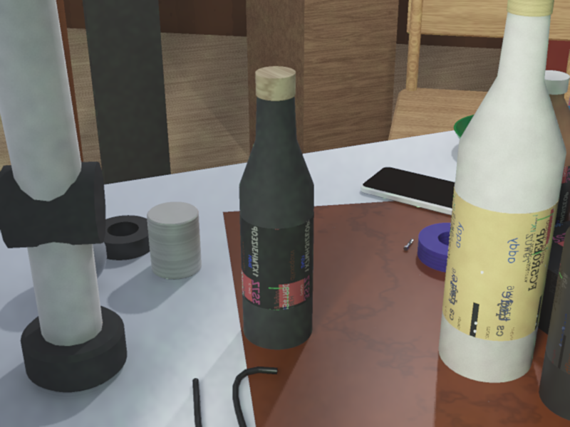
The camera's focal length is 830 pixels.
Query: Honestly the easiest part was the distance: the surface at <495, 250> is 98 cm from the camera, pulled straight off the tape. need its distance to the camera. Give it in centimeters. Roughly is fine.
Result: 98 cm
